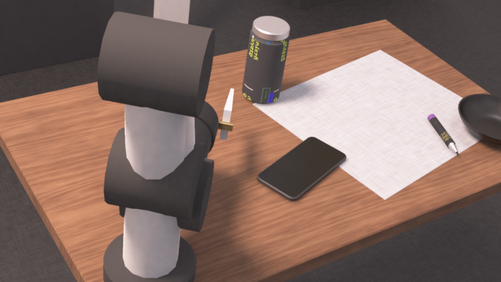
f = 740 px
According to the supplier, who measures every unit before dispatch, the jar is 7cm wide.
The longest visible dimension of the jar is 16cm.
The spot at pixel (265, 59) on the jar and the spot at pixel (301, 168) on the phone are 22cm apart.
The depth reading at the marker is 136cm.
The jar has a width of 7cm.
